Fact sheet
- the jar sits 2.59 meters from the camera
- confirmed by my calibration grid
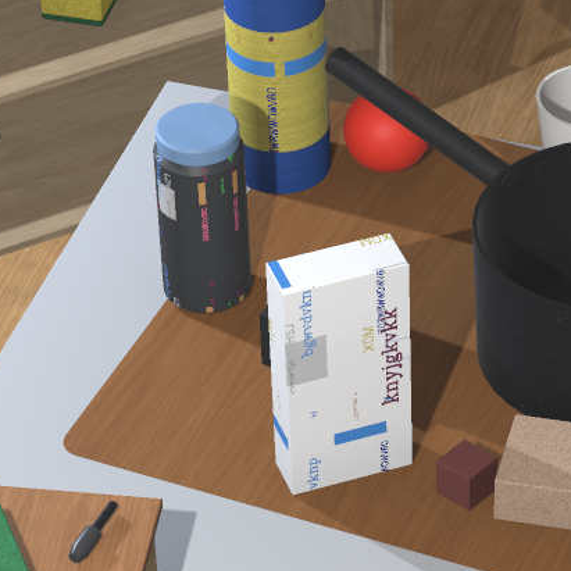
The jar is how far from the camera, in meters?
2.59 meters

